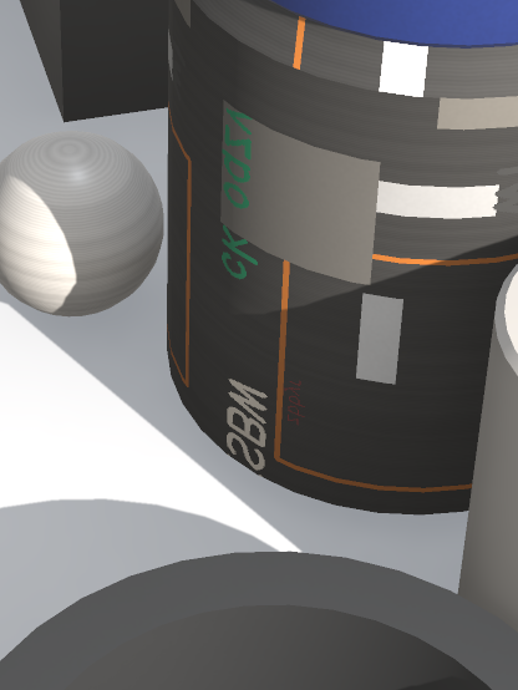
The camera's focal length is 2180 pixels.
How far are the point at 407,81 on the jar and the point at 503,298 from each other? 0.034 m
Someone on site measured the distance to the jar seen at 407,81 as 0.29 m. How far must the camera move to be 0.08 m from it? 0.21 m
